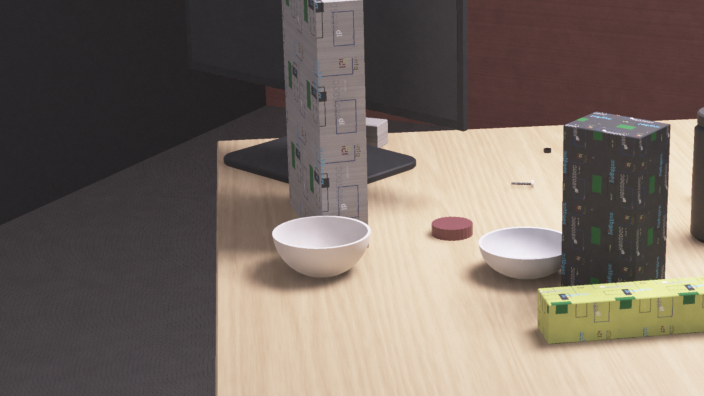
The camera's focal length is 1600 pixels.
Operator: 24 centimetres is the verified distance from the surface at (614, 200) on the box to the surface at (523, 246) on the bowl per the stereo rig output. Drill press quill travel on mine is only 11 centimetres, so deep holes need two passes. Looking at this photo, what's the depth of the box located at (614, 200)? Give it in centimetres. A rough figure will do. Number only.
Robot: 214
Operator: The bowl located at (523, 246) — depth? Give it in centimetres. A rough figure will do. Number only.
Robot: 234
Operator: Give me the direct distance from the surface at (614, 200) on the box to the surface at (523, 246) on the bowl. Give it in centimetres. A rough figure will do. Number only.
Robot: 24
